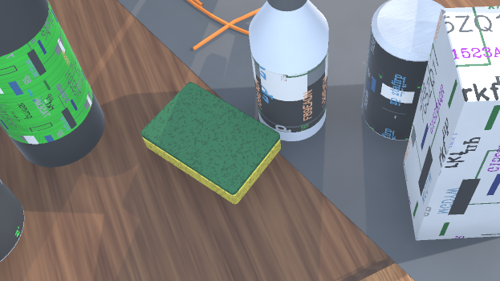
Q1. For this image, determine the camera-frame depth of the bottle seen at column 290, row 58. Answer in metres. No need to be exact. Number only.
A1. 0.45

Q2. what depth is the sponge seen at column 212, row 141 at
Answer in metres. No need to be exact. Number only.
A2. 0.51

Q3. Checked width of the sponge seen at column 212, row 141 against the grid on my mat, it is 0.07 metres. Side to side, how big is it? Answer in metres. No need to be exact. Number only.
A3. 0.07

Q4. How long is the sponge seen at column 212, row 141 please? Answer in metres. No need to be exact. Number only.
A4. 0.11

